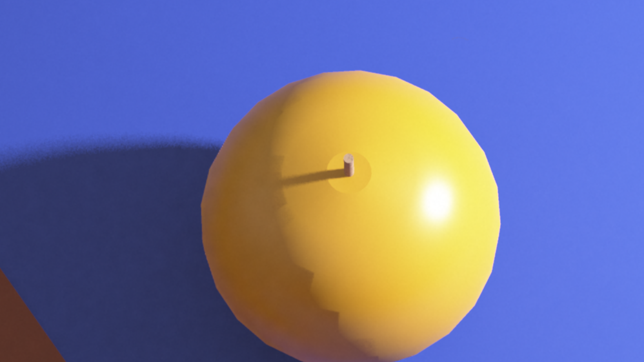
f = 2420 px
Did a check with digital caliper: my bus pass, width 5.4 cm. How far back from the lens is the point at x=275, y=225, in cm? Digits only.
62.2
